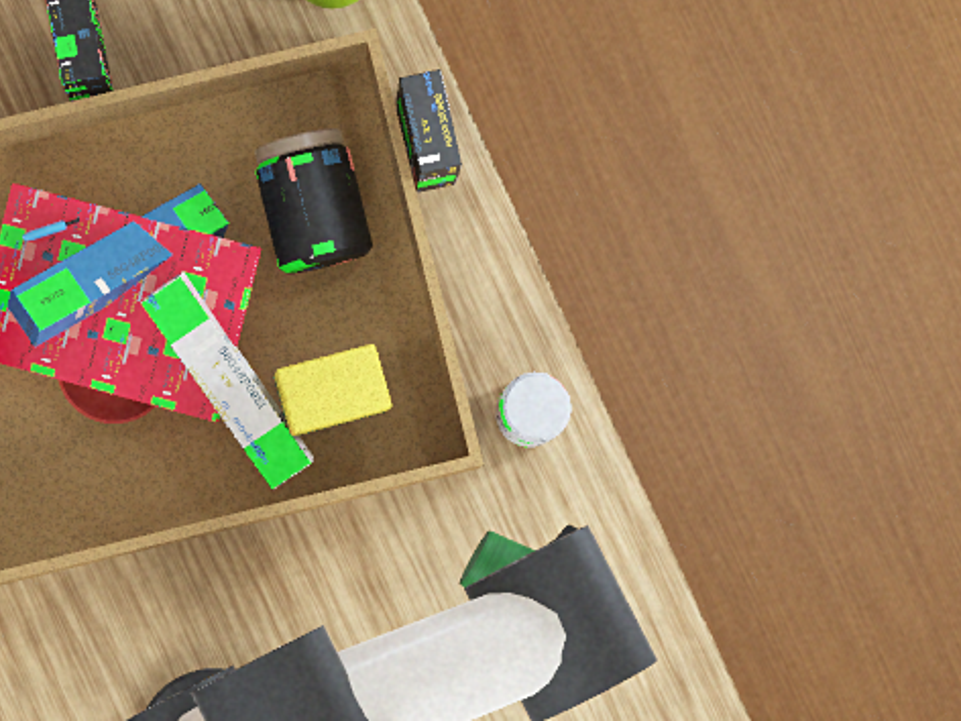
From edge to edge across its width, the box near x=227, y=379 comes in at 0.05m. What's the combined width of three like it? 0.15m.
